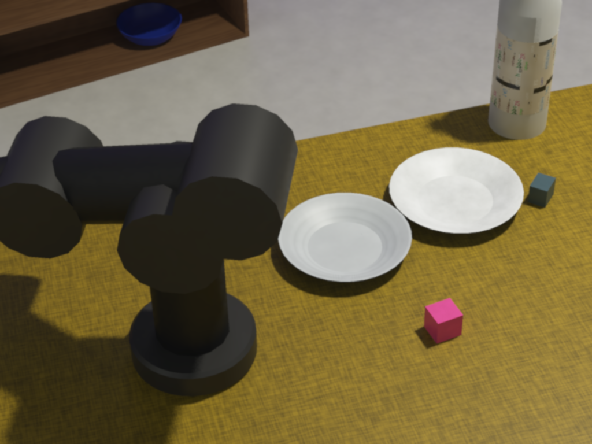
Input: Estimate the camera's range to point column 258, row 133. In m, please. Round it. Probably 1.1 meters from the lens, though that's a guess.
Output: 1.3 meters
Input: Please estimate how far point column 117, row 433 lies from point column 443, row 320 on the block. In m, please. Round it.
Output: 0.4 meters
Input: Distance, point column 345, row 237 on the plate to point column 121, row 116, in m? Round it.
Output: 1.3 meters
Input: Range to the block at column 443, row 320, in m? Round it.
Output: 1.4 meters
